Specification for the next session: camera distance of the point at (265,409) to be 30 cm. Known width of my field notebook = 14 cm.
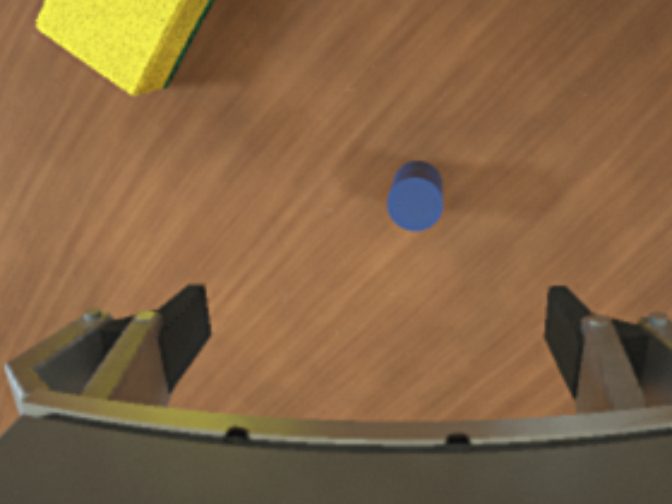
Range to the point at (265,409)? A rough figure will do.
32 cm

